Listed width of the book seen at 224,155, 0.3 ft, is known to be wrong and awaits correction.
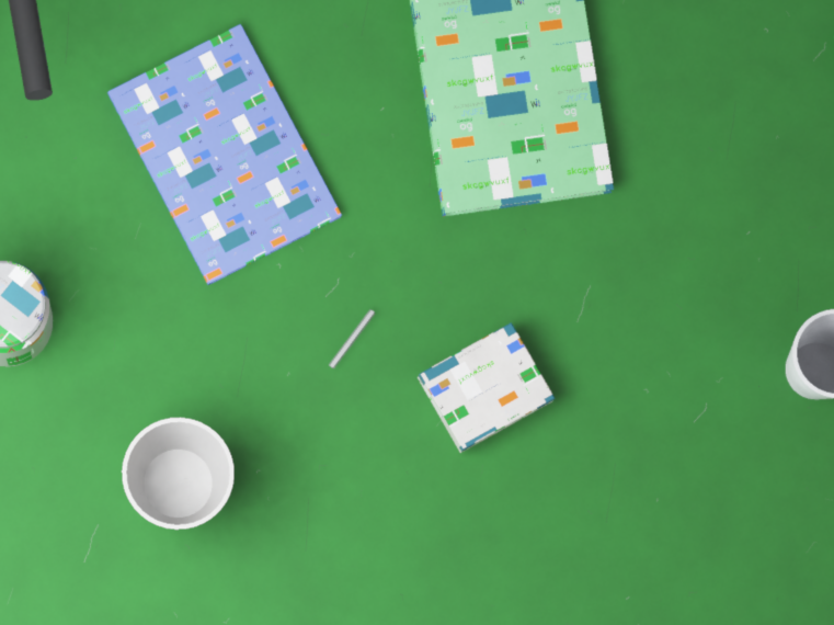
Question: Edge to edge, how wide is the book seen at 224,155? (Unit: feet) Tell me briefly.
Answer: The book seen at 224,155 has a width of 0.4 ft.

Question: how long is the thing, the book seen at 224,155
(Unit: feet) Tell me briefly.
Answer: The overall length of the book seen at 224,155 works out to 0.6 ft.

